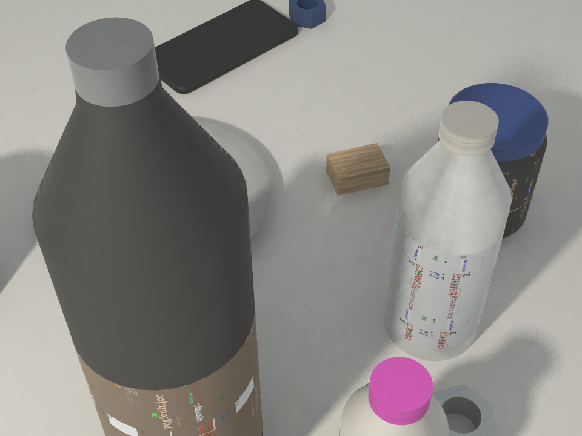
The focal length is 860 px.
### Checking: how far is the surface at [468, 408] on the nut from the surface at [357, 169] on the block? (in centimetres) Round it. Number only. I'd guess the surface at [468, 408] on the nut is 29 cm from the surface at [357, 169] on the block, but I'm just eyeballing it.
21

